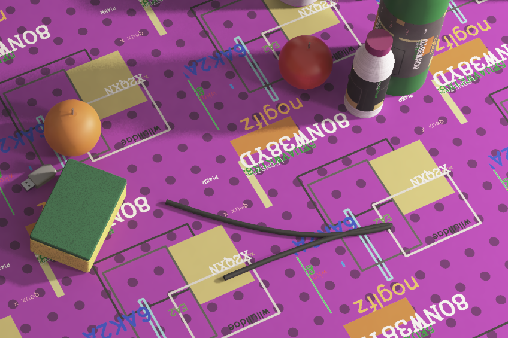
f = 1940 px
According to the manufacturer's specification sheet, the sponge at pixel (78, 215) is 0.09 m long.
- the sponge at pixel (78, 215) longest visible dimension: 0.09 m.
